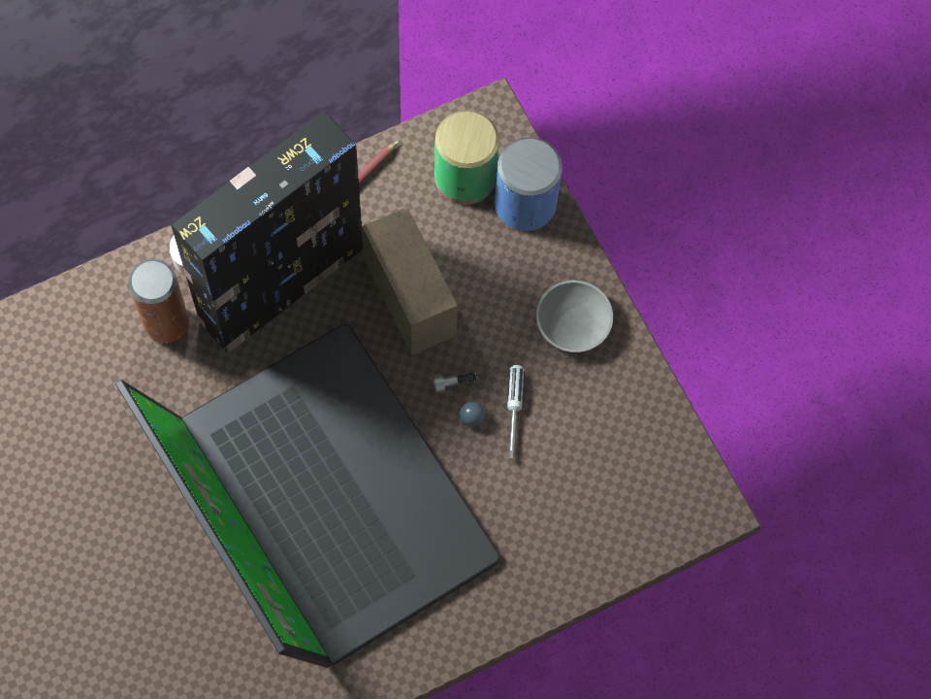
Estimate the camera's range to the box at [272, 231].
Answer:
around 2.1 m
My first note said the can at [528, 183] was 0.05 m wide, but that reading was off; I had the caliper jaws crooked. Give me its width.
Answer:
around 0.07 m
